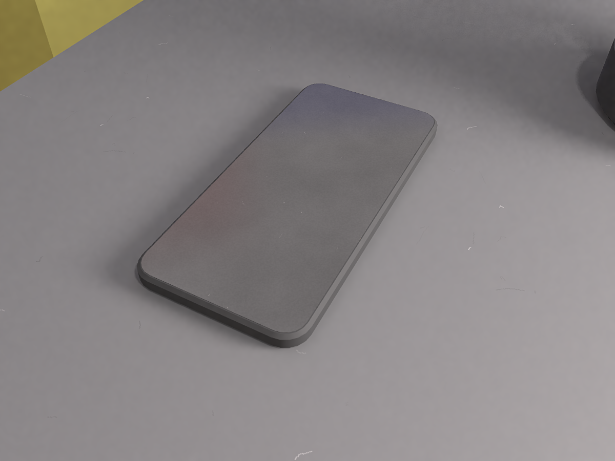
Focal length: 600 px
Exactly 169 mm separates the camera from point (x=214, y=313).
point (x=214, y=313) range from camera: 169 mm
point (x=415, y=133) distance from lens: 226 mm
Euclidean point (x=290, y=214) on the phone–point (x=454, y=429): 82 mm
